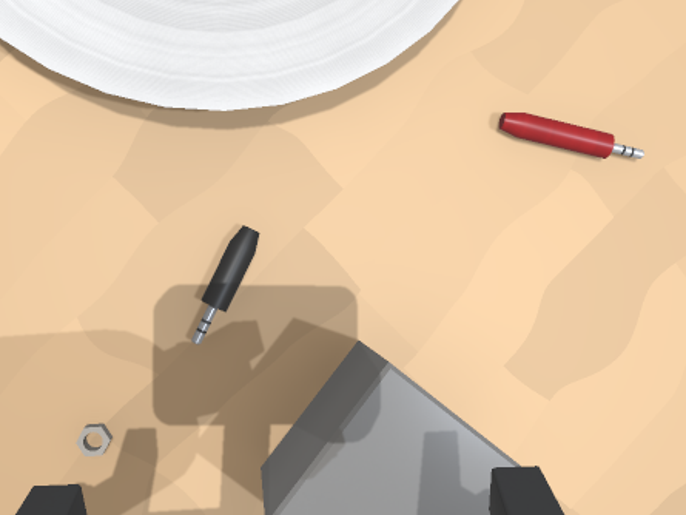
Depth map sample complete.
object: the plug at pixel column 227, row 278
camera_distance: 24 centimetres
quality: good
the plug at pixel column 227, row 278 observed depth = 24 centimetres
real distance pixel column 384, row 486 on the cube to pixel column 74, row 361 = 11.5 centimetres
